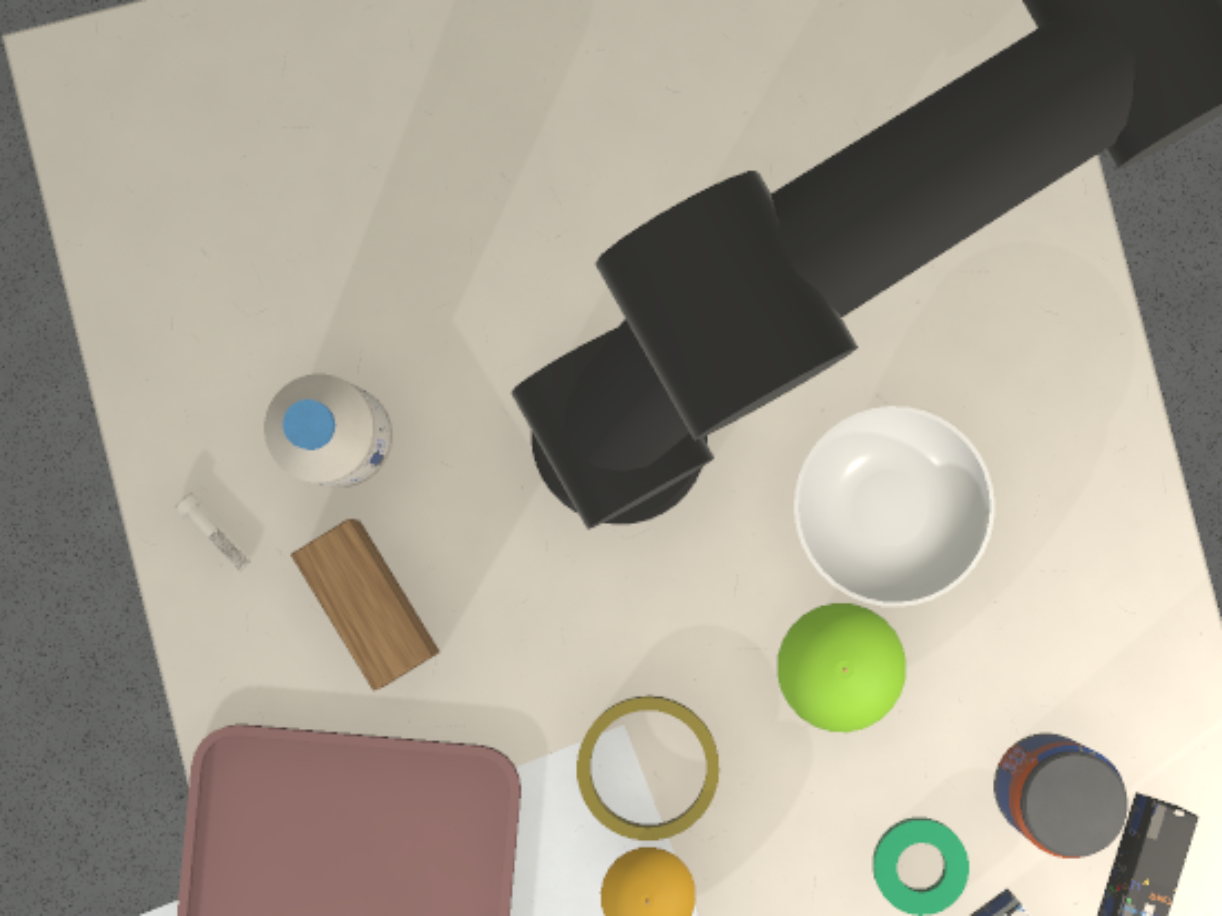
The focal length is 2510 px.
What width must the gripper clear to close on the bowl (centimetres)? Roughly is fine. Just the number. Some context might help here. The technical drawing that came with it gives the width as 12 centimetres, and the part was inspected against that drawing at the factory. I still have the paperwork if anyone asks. 12
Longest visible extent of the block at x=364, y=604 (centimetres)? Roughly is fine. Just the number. 9
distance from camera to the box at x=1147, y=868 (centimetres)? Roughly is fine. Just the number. 148
